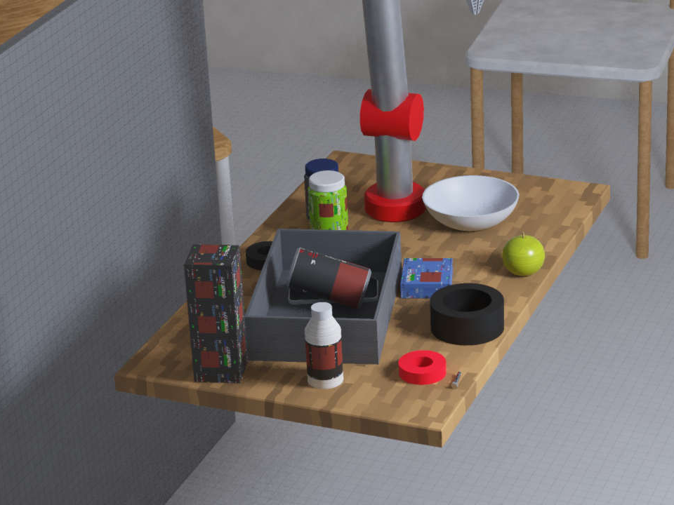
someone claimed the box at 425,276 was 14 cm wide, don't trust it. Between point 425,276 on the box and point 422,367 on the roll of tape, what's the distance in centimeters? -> 28 cm.
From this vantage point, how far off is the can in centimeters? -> 336 cm.
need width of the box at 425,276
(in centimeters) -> 8 cm.
